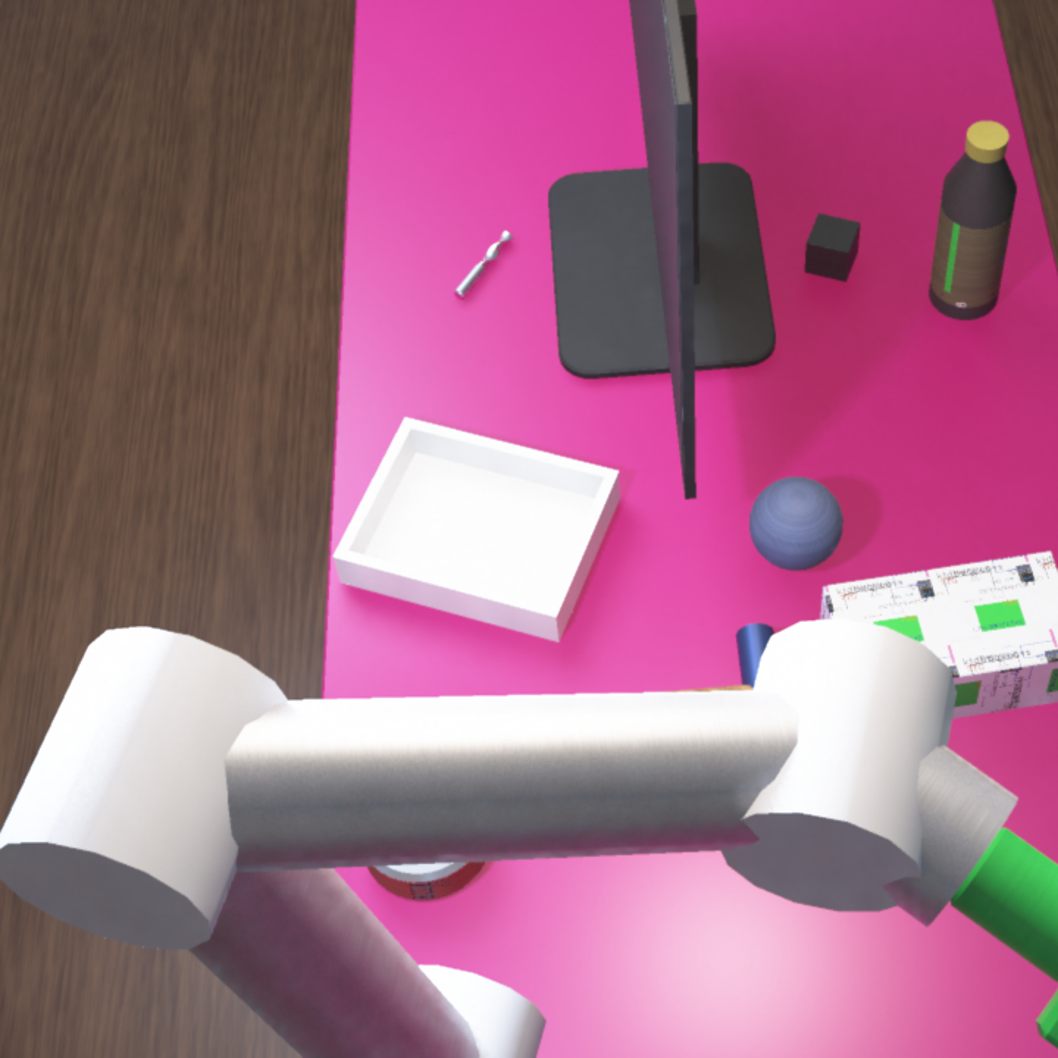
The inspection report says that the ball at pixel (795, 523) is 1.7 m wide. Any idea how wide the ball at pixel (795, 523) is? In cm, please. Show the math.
1.7 m can't be right, so I'll go by the picture.
Depth ≈ 136.5 cm
Edge pixels: (763, 556), (827, 491)
Span in the image = √((827 - 763)² + (556 - 491)²) = 91 px
Focal length ≈ 1950 px
Real span = depth × span in the image / focal length = 136.5 × 91 / 1950 = 6.4 cm
